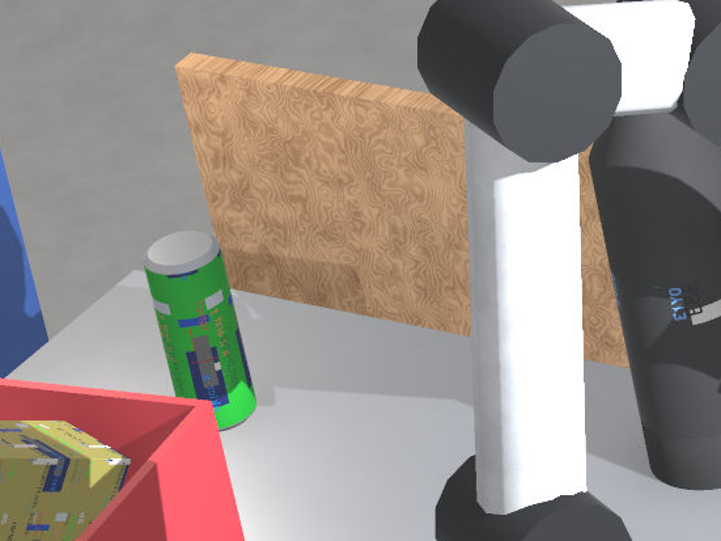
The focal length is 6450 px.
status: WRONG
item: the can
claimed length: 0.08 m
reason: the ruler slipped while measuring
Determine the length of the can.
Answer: 0.14 m
